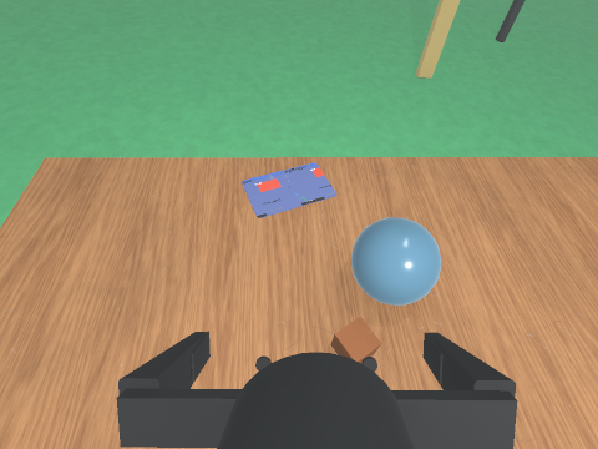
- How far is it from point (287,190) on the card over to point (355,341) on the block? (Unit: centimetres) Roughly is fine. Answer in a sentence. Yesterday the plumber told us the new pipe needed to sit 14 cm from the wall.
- My estimate is 17 cm.
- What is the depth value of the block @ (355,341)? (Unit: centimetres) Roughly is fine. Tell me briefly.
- Somewhere near 22 cm.
